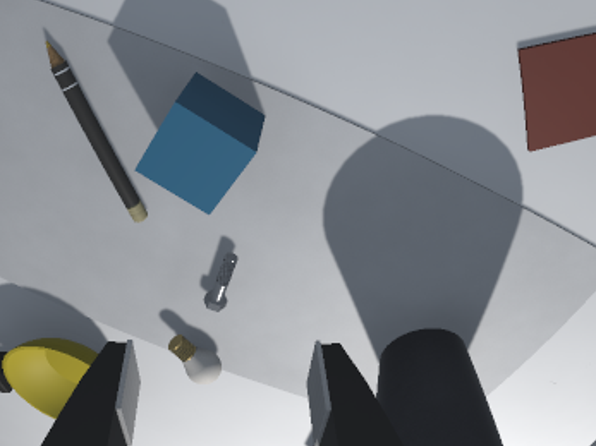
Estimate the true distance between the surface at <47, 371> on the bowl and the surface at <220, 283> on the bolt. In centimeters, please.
About 20.2 cm.
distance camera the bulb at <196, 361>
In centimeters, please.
I'd estimate 32 cm.
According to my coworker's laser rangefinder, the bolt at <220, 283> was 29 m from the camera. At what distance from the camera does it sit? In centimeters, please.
About 29 cm, going by the photo. Is 29 m a typo?
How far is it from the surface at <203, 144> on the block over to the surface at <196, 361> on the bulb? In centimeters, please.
Roughly 17.4 cm.
